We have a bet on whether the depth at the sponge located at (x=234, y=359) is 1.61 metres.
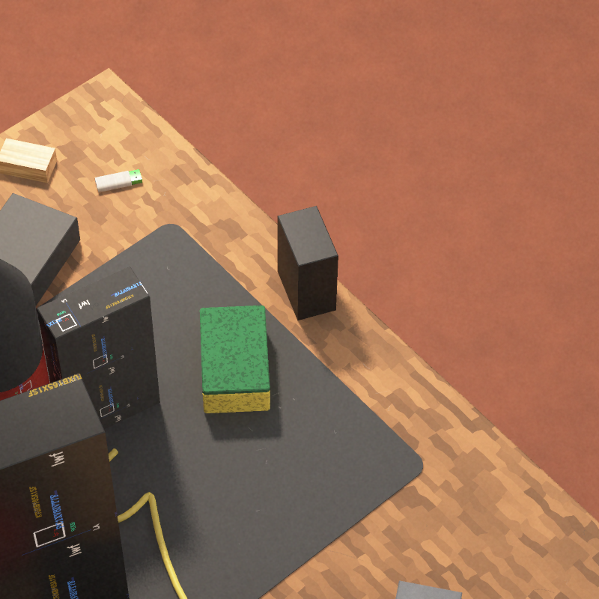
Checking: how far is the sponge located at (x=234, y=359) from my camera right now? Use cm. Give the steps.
Physical size ~ 6.3 cm
Endpoints: (201, 360), (267, 357)
Size in pixels = sqrt((267 - 201)**2 + (360 - 357)**2) = 66 px
Focal length ~ 1860 px
Depth = focal length * physical size / size in pixels = 1860 * 6.3 / 66 = 177.5 cm
